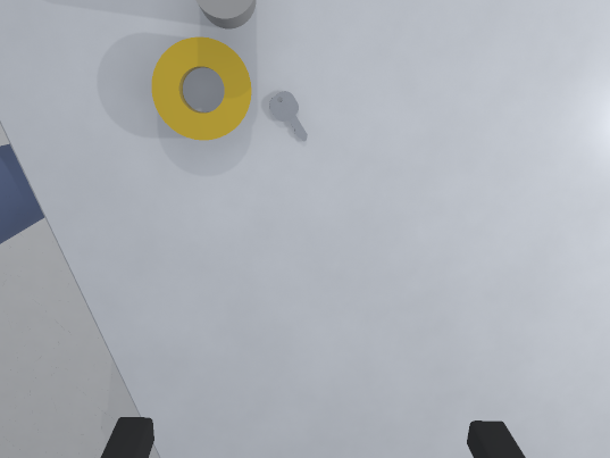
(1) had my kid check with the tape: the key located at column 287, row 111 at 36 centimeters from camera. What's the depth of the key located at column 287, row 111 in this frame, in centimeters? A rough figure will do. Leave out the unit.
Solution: 36
